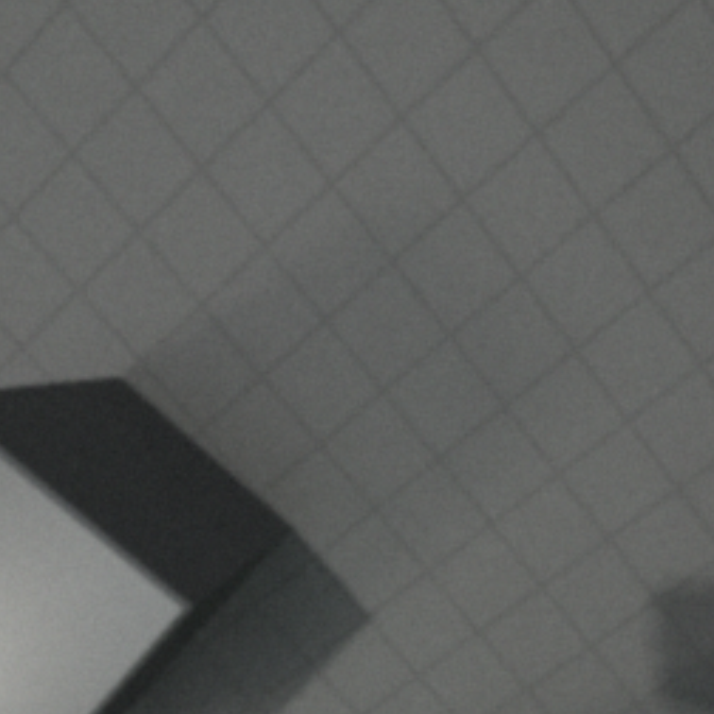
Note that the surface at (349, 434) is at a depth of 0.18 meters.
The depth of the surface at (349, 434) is 0.18 meters.
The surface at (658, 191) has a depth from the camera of 0.16 meters.
